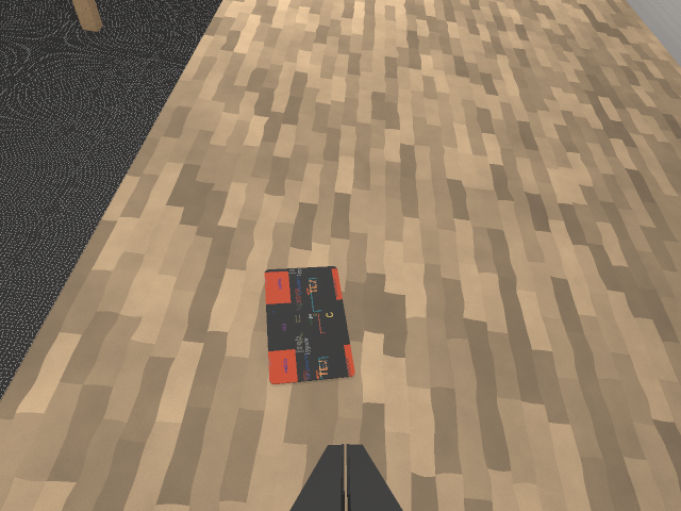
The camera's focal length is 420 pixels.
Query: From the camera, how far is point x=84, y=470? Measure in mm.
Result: 221
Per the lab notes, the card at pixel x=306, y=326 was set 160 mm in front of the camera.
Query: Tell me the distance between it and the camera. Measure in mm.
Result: 160
